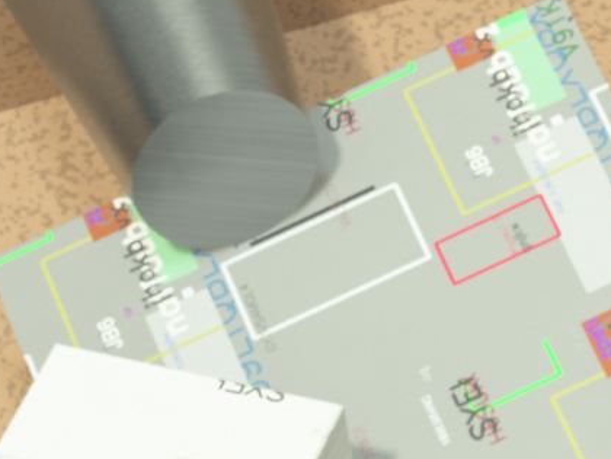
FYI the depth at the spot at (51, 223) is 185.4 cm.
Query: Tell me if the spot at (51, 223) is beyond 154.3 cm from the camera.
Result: Yes.
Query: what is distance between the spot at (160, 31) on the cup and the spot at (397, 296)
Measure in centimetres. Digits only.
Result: 12.5
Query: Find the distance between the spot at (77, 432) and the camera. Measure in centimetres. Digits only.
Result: 160.5
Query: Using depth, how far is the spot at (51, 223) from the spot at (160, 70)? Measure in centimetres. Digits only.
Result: 17.9
